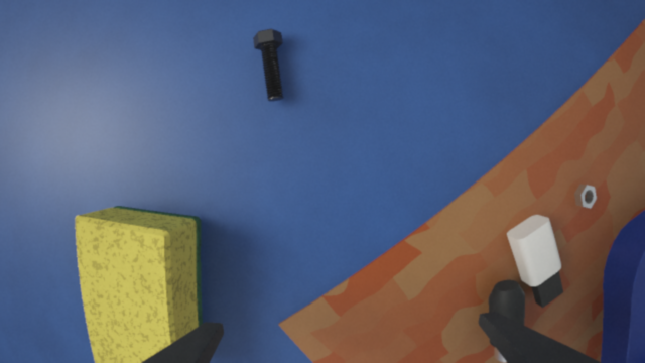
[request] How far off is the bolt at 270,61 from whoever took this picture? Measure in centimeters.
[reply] 14.7 cm
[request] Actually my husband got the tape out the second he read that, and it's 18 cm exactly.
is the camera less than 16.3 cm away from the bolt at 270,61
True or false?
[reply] False
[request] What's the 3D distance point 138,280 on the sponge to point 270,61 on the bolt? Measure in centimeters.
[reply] 14.4 cm
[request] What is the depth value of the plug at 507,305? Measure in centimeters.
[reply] 17.4 cm
